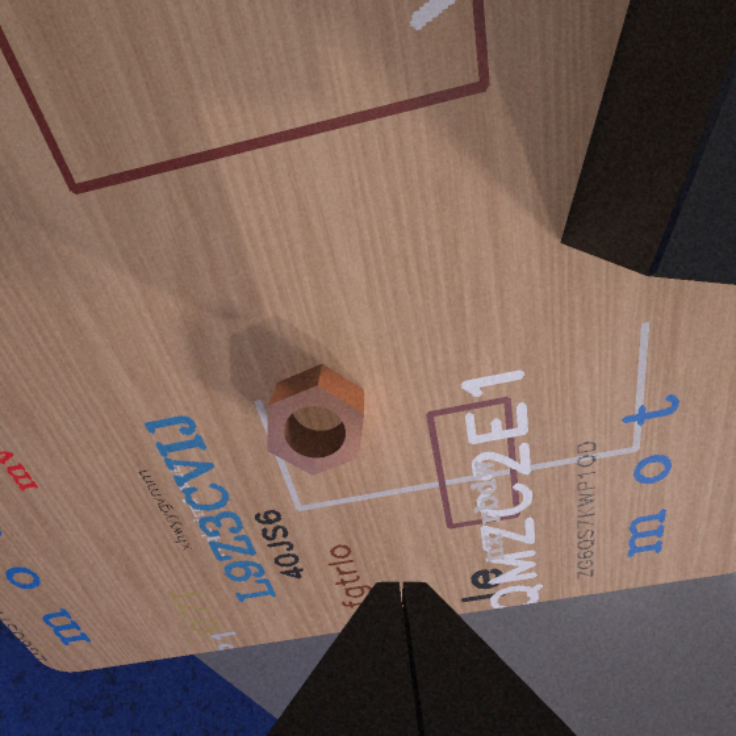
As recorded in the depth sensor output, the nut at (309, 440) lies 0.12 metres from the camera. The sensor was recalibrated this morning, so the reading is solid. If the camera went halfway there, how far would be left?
0.06 metres
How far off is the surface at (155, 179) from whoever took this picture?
0.095 metres
